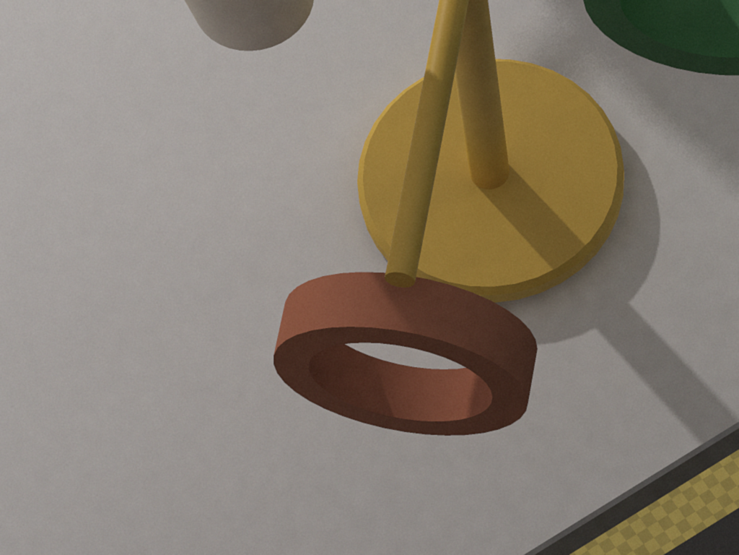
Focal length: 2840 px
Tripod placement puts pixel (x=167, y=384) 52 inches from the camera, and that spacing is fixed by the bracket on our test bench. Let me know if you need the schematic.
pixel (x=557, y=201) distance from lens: 52.2 inches.
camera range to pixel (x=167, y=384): 52 inches.
